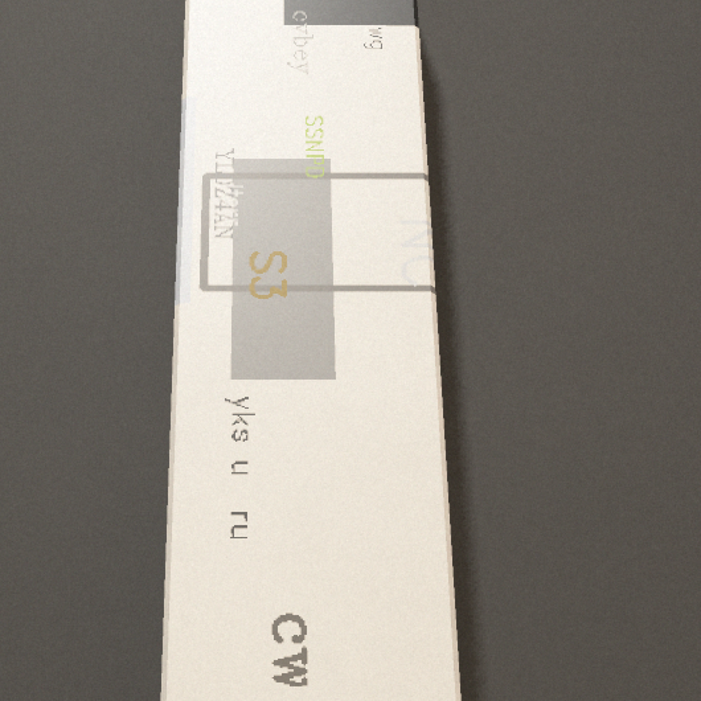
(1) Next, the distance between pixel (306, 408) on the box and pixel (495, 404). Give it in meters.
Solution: 0.056
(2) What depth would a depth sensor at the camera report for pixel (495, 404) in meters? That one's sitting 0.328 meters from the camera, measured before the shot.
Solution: 0.328
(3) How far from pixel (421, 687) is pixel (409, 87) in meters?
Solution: 0.107
